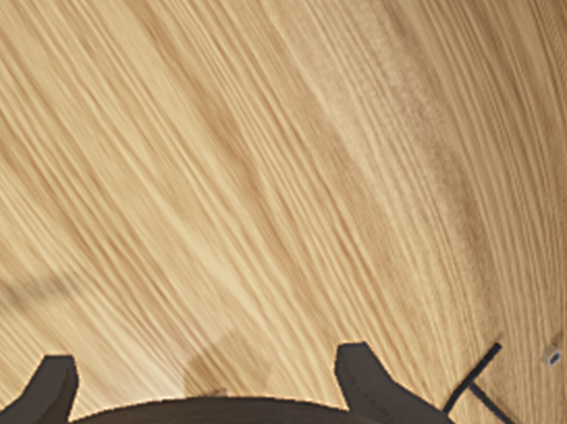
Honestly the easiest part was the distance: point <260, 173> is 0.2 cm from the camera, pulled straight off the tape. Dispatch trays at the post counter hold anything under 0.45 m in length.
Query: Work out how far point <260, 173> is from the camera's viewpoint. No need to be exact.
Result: About 0.2 m, going by the photo. Is 0.2 cm a typo?
